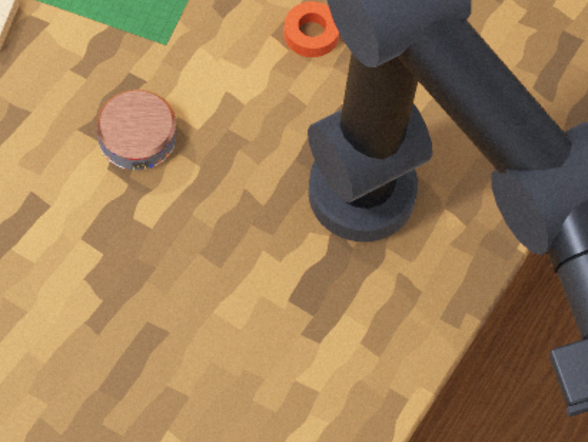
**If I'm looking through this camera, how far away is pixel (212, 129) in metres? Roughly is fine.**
1.9 m

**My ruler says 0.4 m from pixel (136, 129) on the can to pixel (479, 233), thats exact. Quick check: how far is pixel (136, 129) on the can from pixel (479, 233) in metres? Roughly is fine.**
0.4 m

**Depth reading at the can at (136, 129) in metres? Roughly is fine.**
1.9 m

